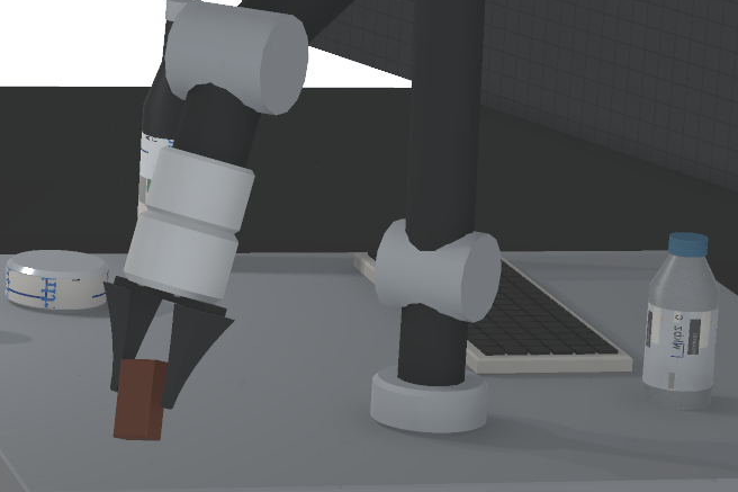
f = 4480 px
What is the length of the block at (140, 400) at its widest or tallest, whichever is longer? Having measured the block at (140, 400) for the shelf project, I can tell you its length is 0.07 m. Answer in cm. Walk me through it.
Real size ~ 7.0 cm, as given
So the length is 7.0 cm.
